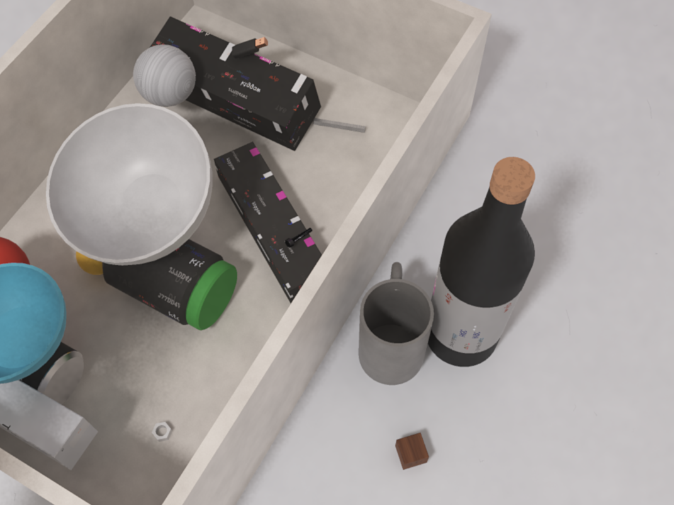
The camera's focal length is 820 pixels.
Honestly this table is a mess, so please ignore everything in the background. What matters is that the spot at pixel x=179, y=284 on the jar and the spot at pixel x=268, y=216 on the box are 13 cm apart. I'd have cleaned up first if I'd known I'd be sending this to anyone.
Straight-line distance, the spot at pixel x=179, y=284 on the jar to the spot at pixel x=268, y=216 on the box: 13 cm.
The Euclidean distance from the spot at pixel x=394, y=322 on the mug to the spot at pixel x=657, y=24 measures 53.7 cm.
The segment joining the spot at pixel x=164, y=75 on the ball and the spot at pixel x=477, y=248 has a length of 40.3 cm.
